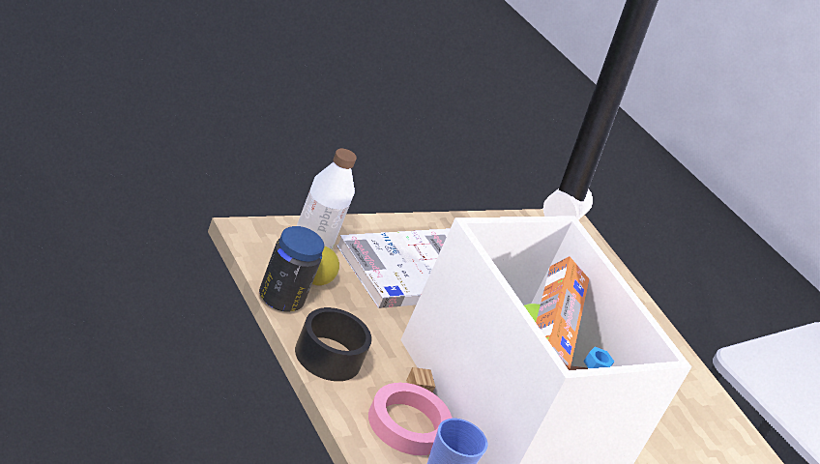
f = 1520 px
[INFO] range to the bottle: 2.11 meters.
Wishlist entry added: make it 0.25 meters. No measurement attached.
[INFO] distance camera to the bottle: 2.11 meters.
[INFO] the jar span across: 0.06 meters.
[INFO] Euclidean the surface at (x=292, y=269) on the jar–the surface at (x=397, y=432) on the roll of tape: 0.27 meters.
